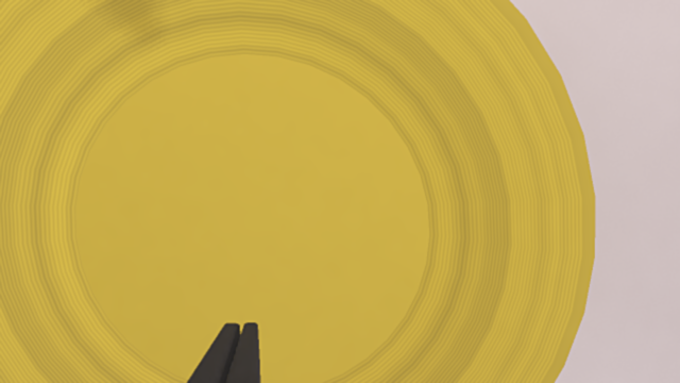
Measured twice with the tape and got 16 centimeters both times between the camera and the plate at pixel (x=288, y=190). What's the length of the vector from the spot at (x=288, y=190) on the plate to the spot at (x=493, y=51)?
Approximately 6.6 centimeters.

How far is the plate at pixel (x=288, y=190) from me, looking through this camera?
16 centimeters.

